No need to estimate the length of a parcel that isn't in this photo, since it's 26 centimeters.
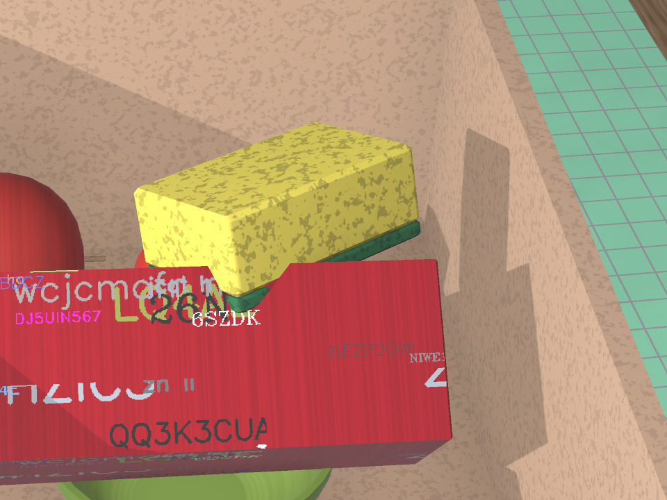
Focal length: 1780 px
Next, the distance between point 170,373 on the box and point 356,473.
Between point 170,373 on the box and point 356,473, the distance is 16.2 centimeters.
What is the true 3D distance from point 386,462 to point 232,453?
From point 386,462 to point 232,453 it is 8.3 centimeters.
